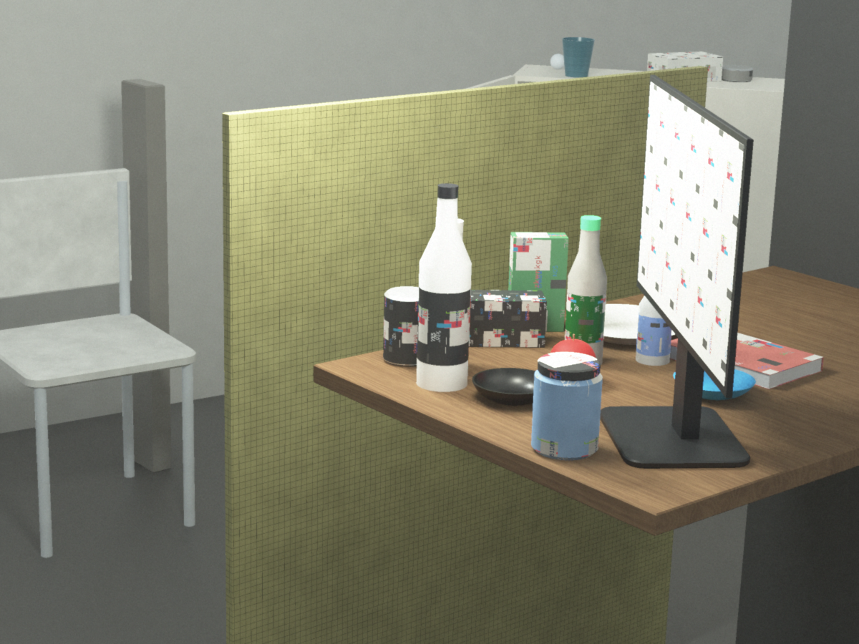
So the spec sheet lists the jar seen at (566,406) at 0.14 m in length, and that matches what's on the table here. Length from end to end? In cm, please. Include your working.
Real size ≈ 14.0 cm (your figure)
No estimate is needed, so the answer is 14.0 cm.
